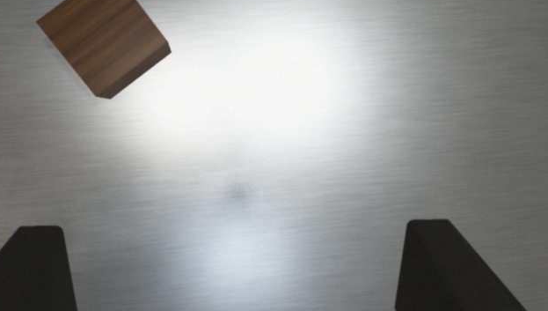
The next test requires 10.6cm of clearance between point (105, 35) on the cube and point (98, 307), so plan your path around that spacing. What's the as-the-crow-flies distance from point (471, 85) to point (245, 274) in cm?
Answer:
14.7
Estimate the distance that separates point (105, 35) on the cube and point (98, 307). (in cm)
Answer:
12.9
